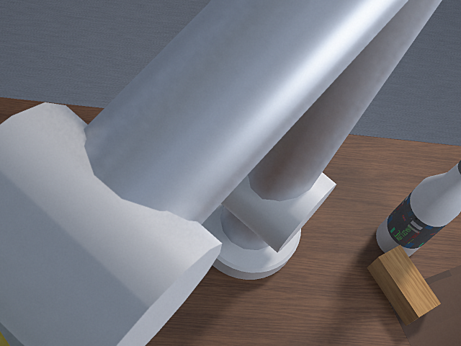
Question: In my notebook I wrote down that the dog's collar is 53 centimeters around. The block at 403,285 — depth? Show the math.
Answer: Physical span ≈ 5.3 cm
Opposite edges: (386, 295), (419, 273)
Span in the image = √((419 - 386)² + (295 - 273)²) = 40 px
Focal length ≈ 730 px
Depth = focal length × physical span / span in the image = 730 × 5.3 / 40 = 96.7 cm
